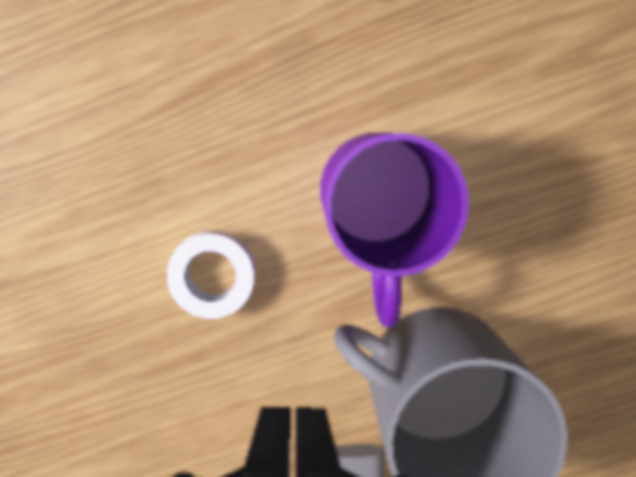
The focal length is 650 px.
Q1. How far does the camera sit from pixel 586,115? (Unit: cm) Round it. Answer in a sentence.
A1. The depth of pixel 586,115 is 39 cm.

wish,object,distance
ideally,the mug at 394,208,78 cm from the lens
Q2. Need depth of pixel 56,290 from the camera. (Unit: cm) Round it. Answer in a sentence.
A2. The camera is separated from pixel 56,290 by 40 cm.

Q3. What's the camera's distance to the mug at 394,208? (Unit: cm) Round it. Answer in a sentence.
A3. The depth of the mug at 394,208 is 40 cm.

